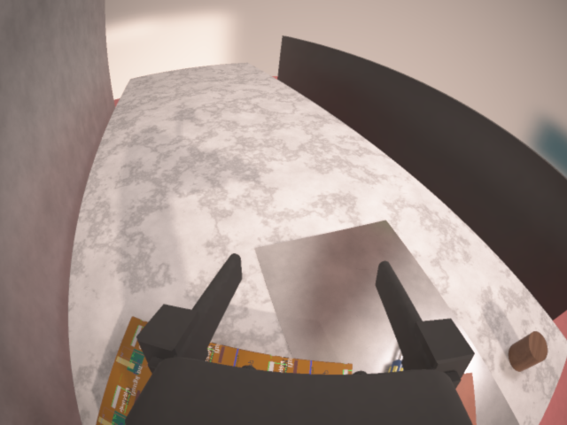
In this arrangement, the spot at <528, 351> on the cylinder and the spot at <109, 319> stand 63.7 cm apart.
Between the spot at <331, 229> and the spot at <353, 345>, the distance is 21.3 cm.
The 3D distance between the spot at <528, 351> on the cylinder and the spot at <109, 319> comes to 63.7 cm.
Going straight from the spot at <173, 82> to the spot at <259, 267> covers 118 cm.
